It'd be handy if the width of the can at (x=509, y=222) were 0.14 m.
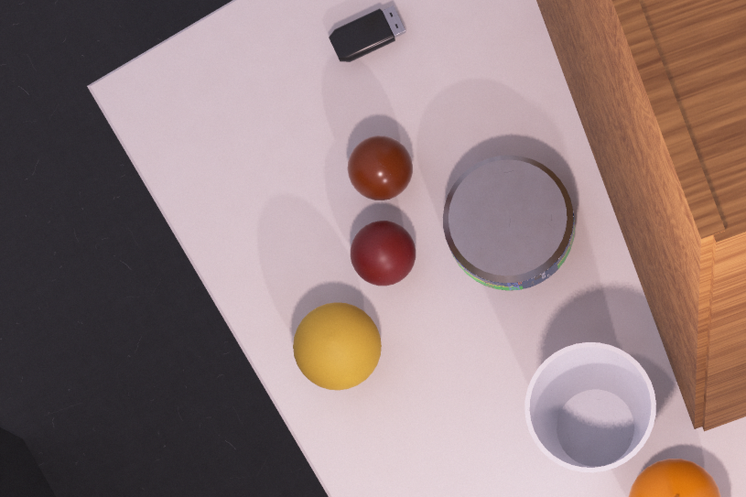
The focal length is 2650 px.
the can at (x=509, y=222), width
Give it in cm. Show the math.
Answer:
Distance from the camera ~ 171.3 cm
Opposite edges: (449, 248), (569, 196)
Span in pixels = sqrt((569 - 449)**2 + (248 - 196)**2) = 131 px
Physical span = distance from the camera * span in pixels / focal length = 171.3 * 131 / 2650 = 8.5 cm
